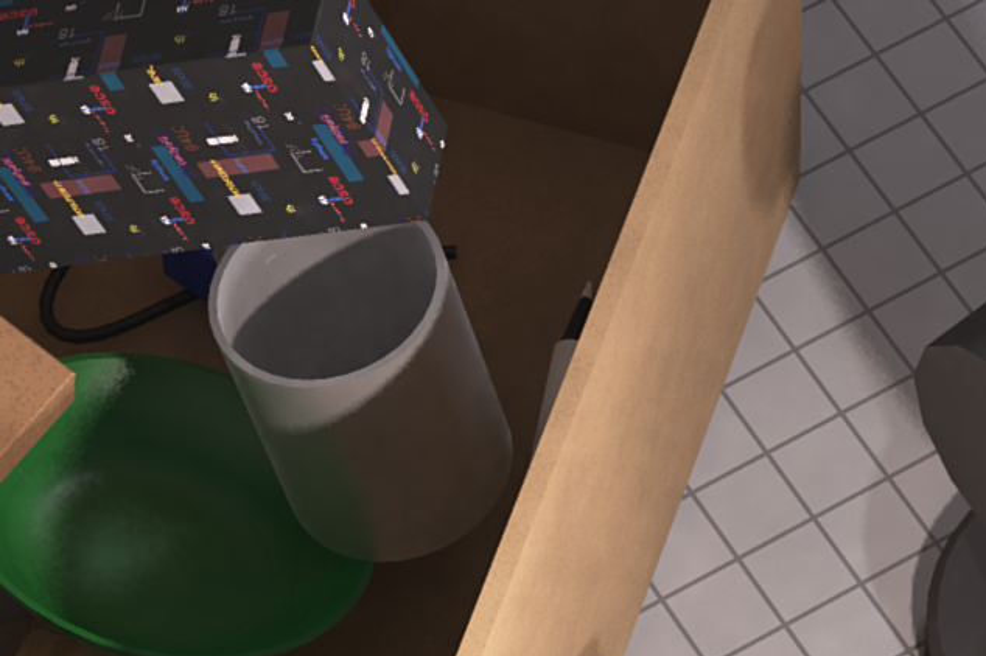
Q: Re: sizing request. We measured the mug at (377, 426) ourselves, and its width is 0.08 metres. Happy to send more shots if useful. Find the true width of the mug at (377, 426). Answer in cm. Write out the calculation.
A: Physical size = 8.0 cm (your figure)
Answer: 8.0 cm
